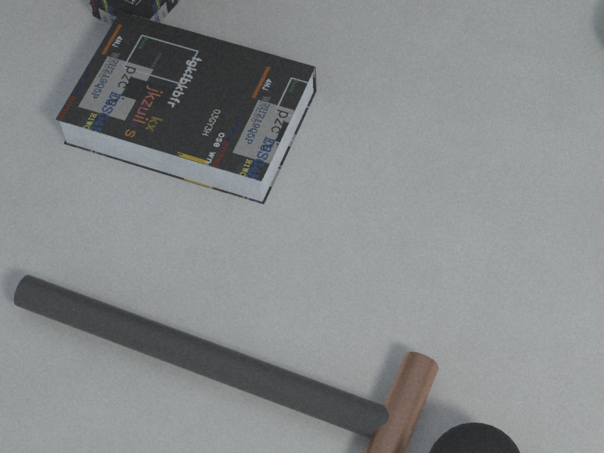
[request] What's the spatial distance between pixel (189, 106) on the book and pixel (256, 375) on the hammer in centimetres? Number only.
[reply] 23.8
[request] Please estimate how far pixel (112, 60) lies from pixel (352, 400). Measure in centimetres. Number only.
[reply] 35.3
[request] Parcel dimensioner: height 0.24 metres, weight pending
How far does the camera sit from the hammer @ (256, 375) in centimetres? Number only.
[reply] 87.7
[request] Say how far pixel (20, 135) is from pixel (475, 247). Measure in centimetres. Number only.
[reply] 38.1
